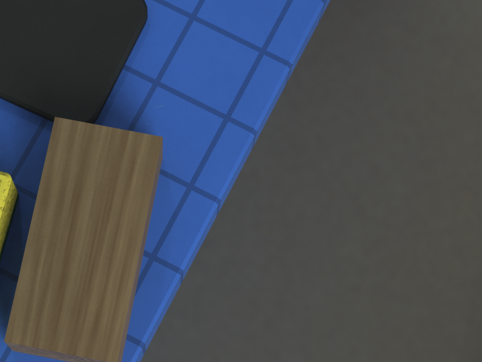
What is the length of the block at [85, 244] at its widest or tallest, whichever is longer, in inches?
4.3in.
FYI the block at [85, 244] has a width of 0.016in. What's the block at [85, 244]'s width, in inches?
About 2.1in, going by the photo. Is 0.016in a typo?
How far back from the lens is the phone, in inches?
24in.
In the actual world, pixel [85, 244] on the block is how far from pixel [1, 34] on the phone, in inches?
4.8in.
